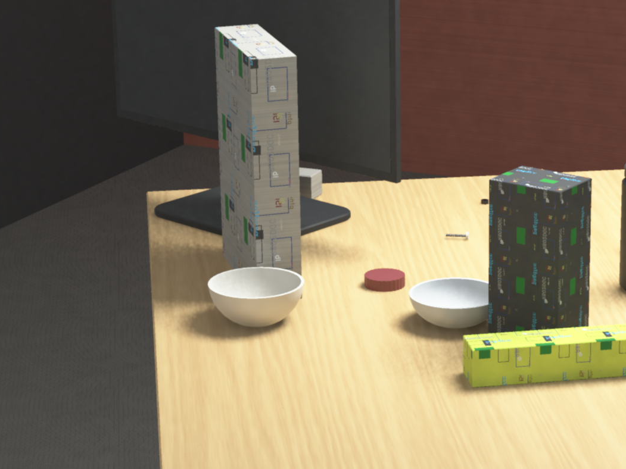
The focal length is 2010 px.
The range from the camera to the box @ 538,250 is 7 ft.
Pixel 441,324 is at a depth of 7 ft.
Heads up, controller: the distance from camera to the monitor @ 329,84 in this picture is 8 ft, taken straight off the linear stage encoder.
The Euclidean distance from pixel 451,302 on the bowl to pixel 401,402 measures 1 ft.
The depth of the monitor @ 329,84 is 8 ft.
